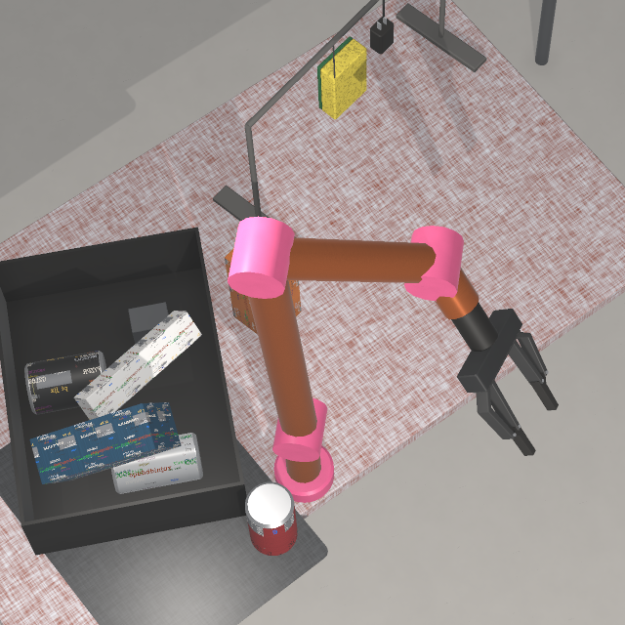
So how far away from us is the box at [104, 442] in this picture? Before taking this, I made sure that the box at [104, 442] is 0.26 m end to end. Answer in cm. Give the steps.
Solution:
True size ~ 26.0 cm (your figure)
Endpoints: (36, 464), (173, 421)
Apparent size = sqrt((173 - 36)**2 + (464 - 421)**2) = 144 px
Focal length ~ 1940 px
Distance = focal length * true size / apparent size = 1940 * 26.0 / 144 = 350.3 cm
